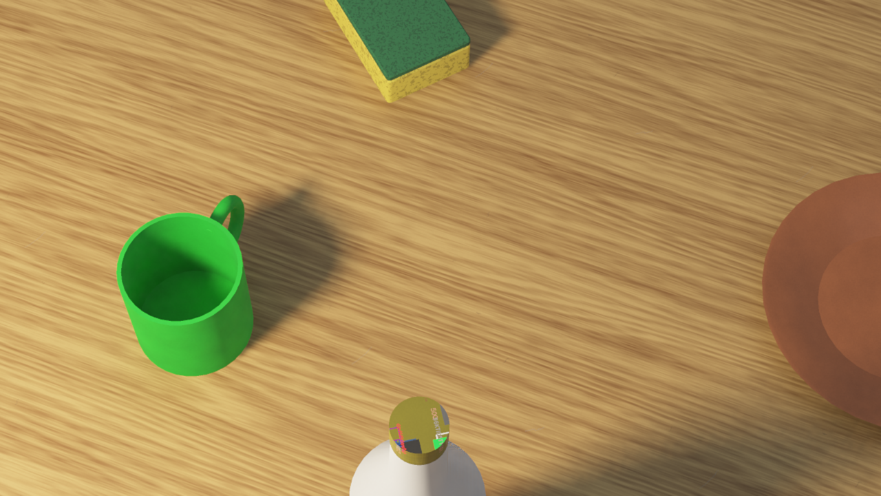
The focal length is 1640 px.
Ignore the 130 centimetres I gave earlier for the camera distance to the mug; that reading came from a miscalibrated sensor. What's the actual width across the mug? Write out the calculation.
Depth ≈ 109.1 cm
Opposite edges: (120, 293), (247, 282)
Apparent span = √((247 - 120)² + (293 - 282)²) = 127 px
Physical span = depth · apparent span / focal length = 109.1 · 127 / 1640 = 8.4 cm
